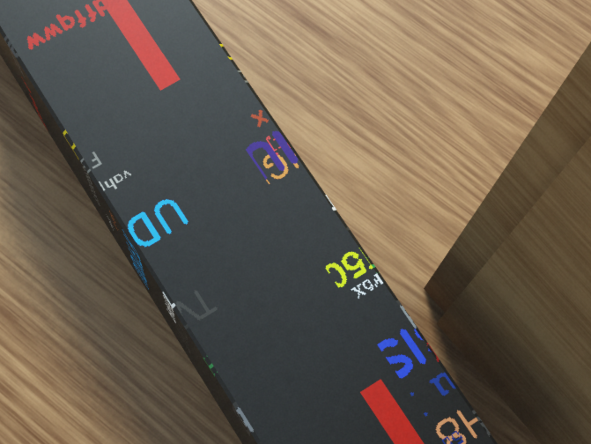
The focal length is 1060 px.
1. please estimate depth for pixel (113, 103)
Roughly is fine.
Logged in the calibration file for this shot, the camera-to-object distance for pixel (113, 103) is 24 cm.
24 cm
